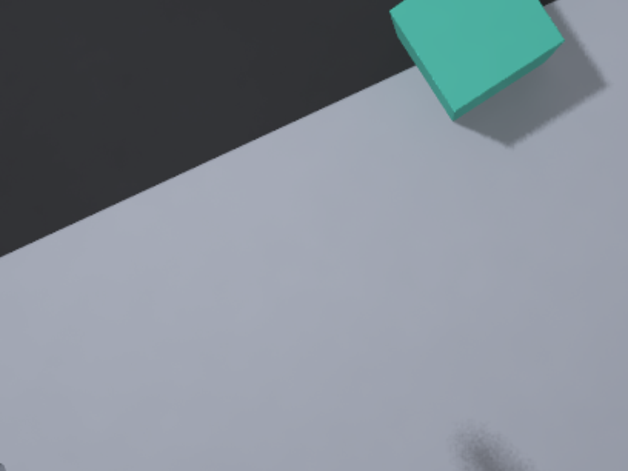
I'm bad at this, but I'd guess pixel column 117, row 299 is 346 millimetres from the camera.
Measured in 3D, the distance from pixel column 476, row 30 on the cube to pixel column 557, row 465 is 165 millimetres.
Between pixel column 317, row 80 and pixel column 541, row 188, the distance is 95 millimetres.
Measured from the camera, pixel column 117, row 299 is 267 millimetres away.
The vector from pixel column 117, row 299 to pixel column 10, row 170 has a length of 76 millimetres.
